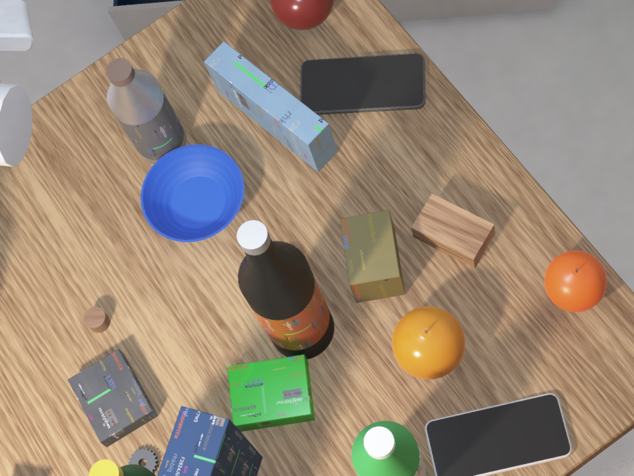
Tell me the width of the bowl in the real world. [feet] 0.4
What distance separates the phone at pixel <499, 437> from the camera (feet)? 4.9
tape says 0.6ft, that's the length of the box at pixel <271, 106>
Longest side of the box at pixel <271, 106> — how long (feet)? 0.6
